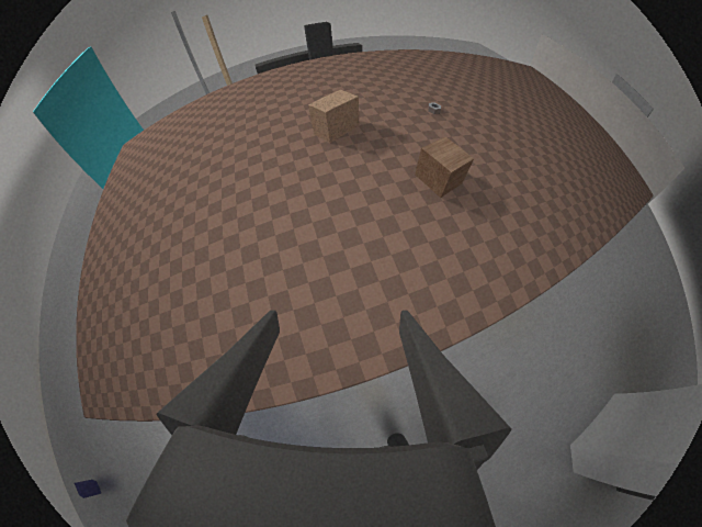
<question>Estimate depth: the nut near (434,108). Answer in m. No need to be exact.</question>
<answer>0.4 metres</answer>
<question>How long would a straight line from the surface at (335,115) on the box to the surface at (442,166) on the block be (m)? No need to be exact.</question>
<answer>0.19 metres</answer>
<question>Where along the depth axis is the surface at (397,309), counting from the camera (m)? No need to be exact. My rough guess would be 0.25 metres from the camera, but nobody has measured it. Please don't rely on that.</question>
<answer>0.26 metres</answer>
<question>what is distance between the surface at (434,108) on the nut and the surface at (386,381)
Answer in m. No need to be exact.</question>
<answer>1.08 metres</answer>
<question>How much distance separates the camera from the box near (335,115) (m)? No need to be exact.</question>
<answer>0.33 metres</answer>
